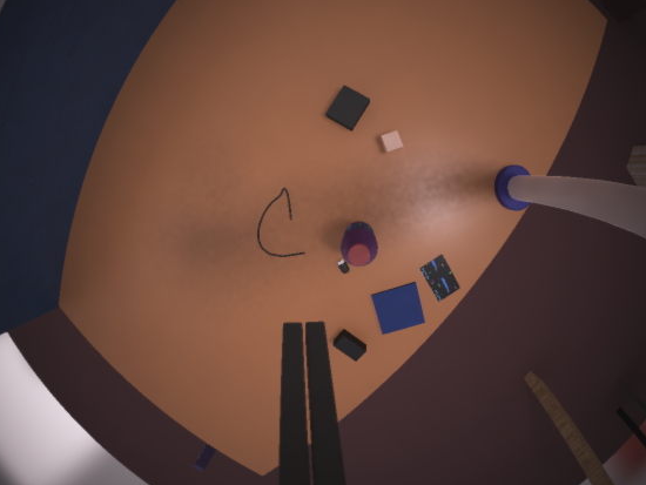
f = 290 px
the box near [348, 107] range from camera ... 47.3cm.
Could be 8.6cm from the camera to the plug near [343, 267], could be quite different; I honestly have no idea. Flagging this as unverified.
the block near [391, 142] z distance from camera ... 47.6cm.
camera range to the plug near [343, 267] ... 55cm.
